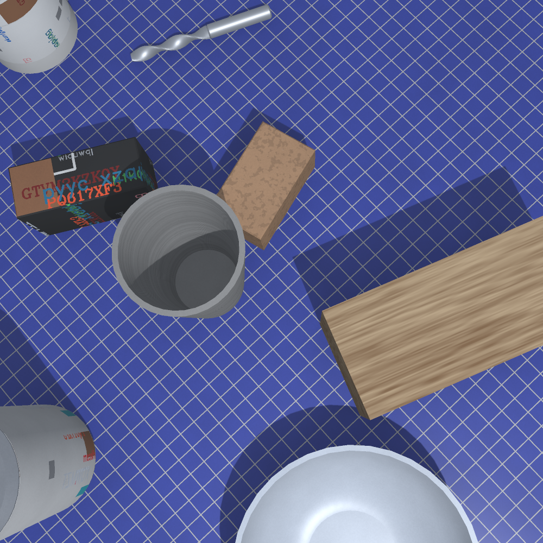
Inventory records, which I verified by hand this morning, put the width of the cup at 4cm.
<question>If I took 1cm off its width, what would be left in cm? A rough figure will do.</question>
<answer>3cm</answer>
